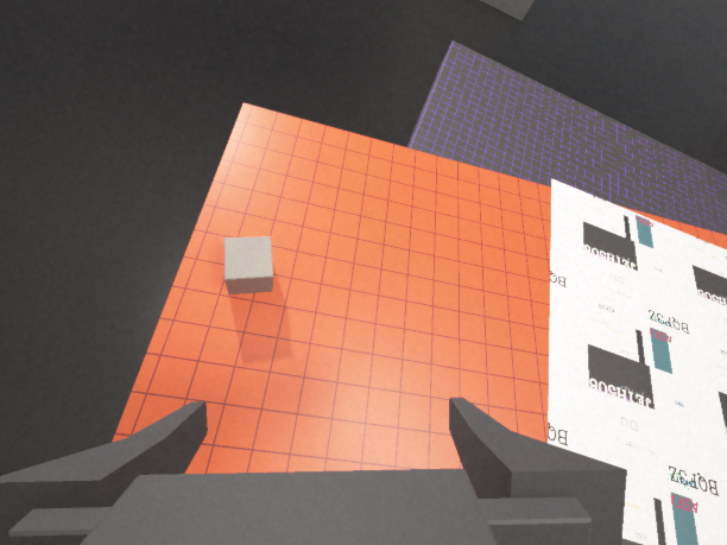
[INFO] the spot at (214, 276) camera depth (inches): 8
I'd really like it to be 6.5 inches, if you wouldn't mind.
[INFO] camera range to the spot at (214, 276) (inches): 8
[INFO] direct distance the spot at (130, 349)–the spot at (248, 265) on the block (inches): 36.5
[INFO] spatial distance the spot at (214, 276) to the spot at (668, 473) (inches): 11.6
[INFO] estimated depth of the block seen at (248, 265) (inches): 7.3
